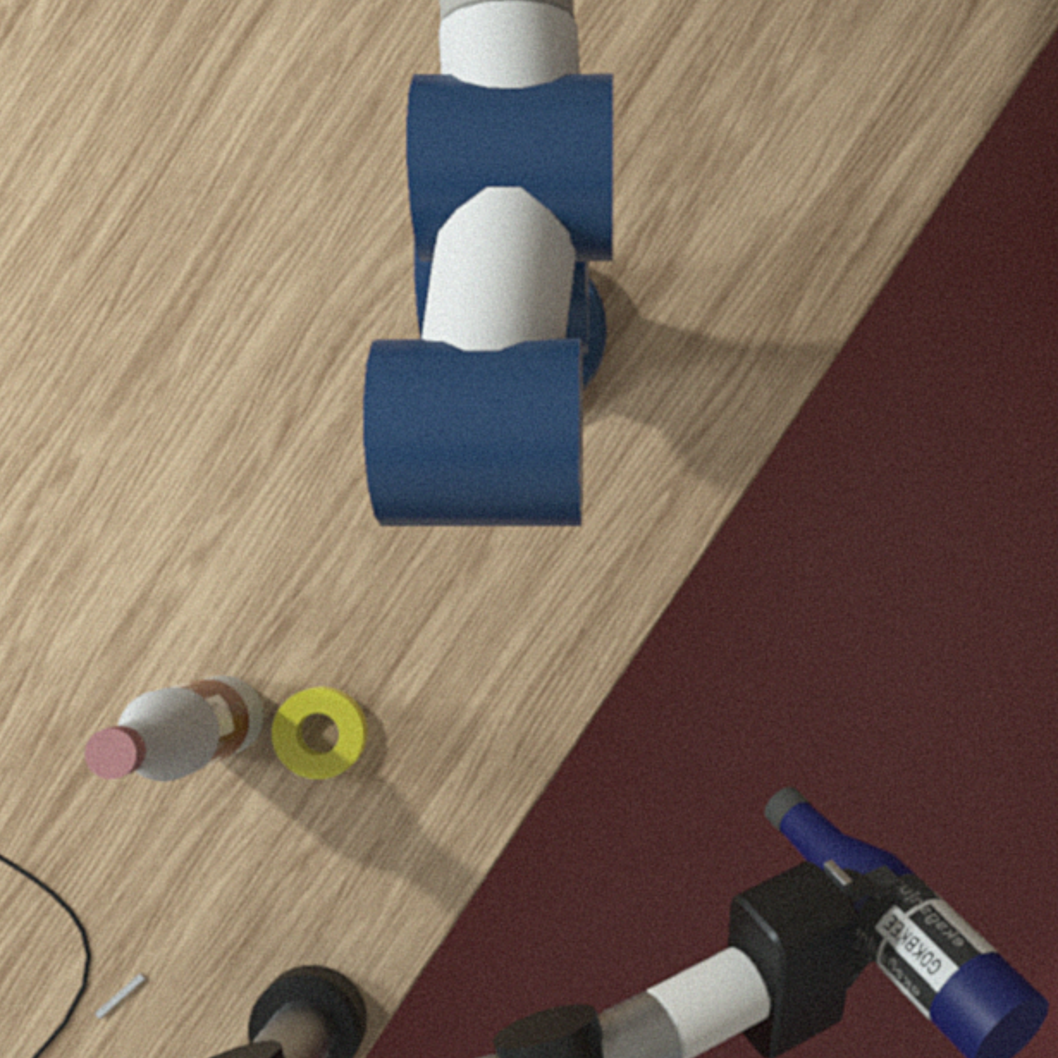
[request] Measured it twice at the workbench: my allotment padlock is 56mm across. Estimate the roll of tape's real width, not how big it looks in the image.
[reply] 70mm
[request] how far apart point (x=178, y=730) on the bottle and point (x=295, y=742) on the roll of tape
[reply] 154mm
